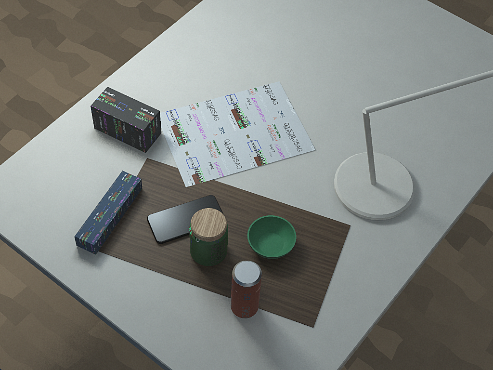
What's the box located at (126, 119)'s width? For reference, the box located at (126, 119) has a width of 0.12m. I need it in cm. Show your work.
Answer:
Physical size ≈ 12.0 cm, as given
So the width is 12.0 cm.
